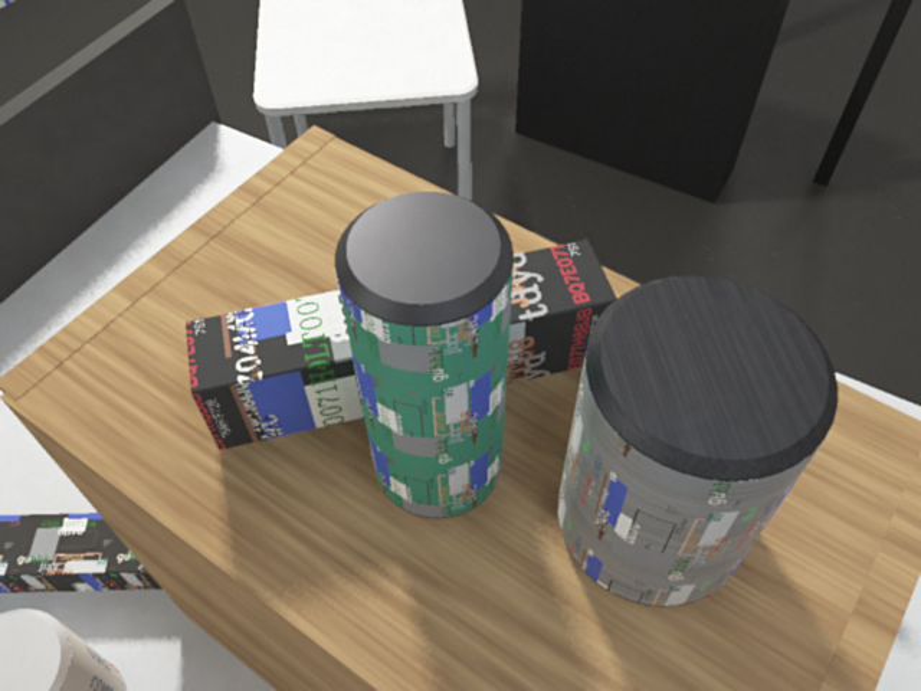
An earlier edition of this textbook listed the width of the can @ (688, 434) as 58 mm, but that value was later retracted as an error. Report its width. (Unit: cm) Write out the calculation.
Distance from the camera ≈ 24.7 cm
Edges: (583, 370), (779, 505)
Size in the image = √((779 − 583)² + (505 − 370)²) = 238 px
Focal length ≈ 820 px
Real size = distance from the camera × size in the image ÷ focal length = 24.7 × 238 ÷ 820 = 7.2 cm
